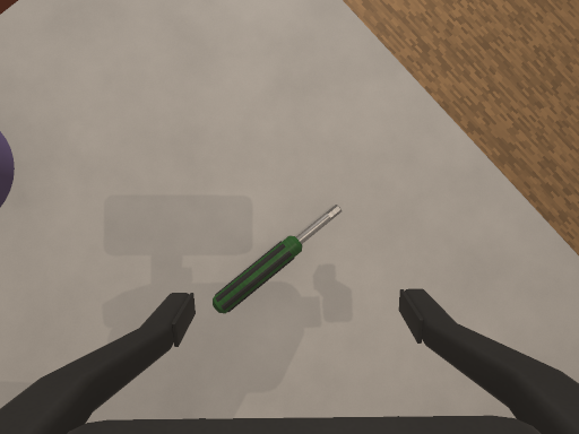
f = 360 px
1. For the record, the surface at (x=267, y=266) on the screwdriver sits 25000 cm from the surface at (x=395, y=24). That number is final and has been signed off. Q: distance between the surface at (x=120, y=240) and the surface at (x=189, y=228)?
about 5 cm
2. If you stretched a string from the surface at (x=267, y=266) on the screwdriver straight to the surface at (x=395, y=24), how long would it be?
That 25000 cm doesn't fit this picture. I'd estimate 109.3 cm.
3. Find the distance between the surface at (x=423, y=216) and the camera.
about 27.1 cm
